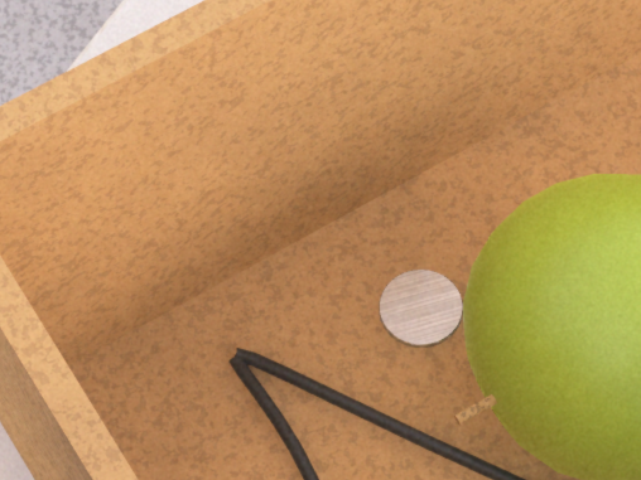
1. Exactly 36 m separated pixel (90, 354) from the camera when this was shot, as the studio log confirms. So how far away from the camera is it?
That 36 m doesn't fit this picture. I'd estimate 0.657 m.
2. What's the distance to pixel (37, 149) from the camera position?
about 0.562 m
